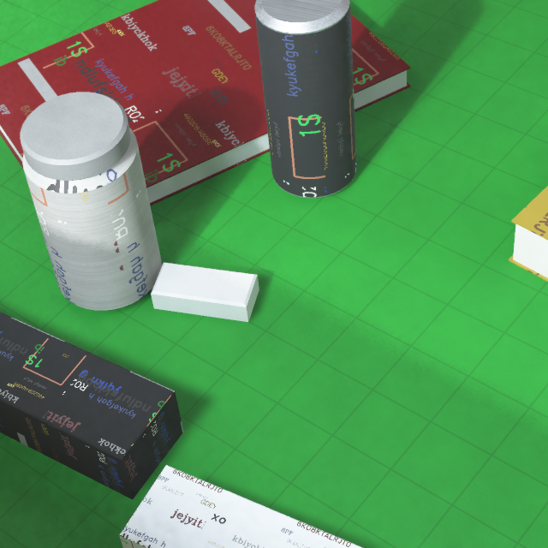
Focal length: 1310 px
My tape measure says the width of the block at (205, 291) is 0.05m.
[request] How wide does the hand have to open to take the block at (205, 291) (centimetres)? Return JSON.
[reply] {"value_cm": 5}
